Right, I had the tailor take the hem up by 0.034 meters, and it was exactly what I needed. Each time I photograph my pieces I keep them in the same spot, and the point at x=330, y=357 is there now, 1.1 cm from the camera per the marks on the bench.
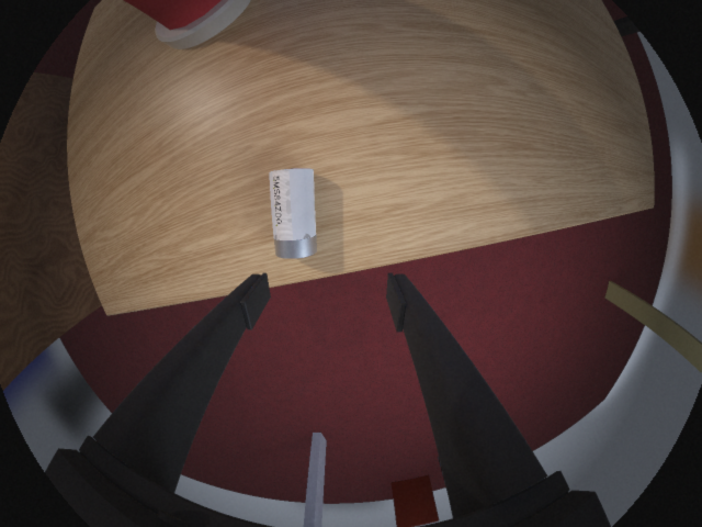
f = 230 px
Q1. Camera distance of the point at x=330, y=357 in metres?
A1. That 1.1 cm doesn't fit this picture. I'd estimate 1.079 meters.

